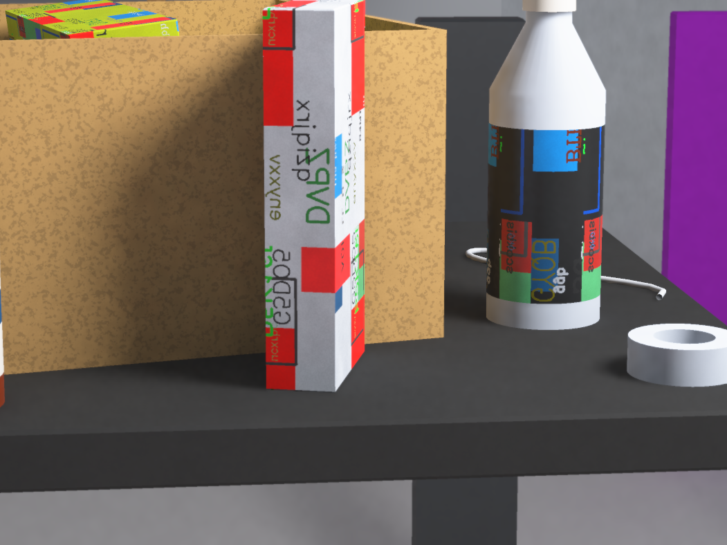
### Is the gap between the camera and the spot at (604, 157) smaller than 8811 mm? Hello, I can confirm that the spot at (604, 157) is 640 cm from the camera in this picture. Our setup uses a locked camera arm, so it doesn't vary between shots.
Yep.

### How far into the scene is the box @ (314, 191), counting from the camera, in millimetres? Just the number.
1070

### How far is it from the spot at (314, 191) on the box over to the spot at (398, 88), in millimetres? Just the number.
144

